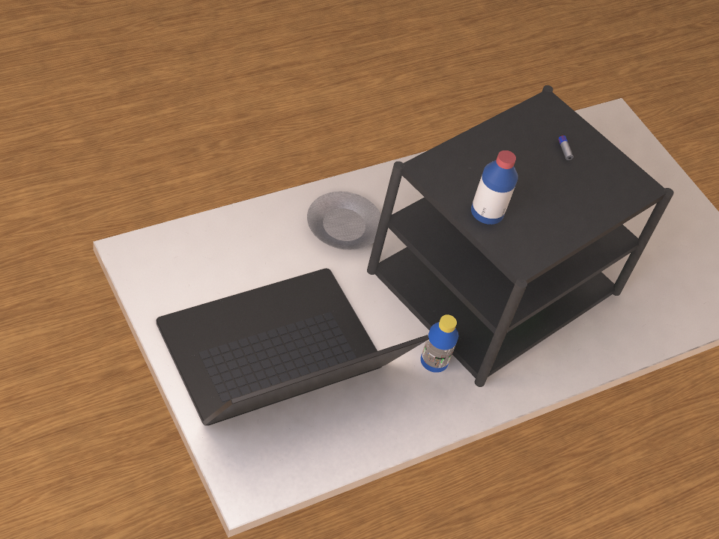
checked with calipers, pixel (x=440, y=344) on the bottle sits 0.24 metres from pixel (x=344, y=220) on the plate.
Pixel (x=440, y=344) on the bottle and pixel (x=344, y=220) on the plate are 0.24 metres apart.
